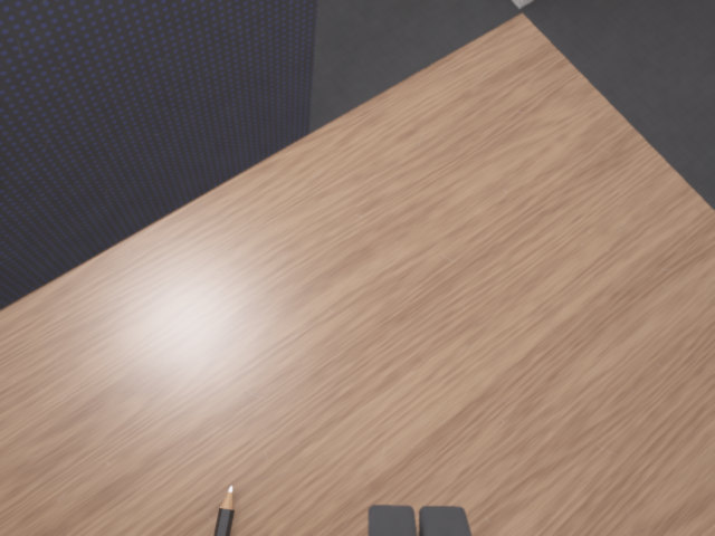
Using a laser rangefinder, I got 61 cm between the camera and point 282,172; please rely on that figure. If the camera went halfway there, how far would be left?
30.5 cm

